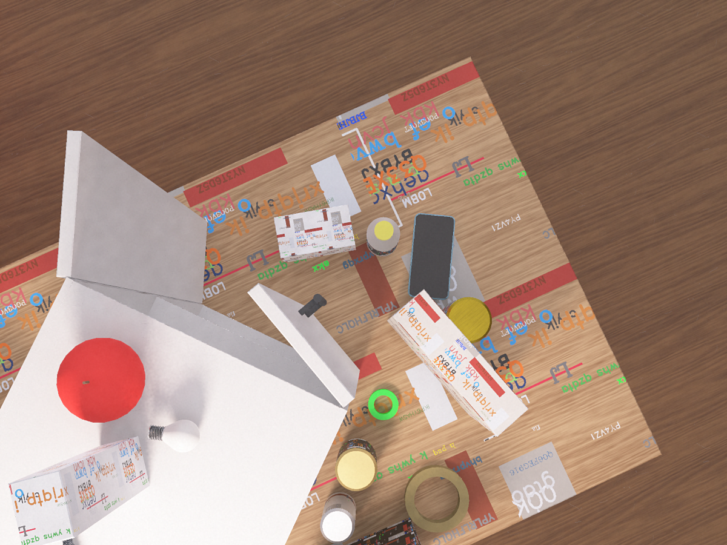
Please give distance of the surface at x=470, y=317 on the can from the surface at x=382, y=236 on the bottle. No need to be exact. around 8 inches
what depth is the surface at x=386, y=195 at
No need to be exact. around 54 inches
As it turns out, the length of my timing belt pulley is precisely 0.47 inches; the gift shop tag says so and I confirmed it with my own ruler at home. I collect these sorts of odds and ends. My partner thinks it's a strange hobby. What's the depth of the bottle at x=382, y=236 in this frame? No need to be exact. around 49 inches
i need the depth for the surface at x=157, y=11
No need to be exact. around 87 inches
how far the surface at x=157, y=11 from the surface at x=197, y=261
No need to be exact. around 46 inches
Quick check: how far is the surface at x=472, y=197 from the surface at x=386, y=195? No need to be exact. around 6 inches
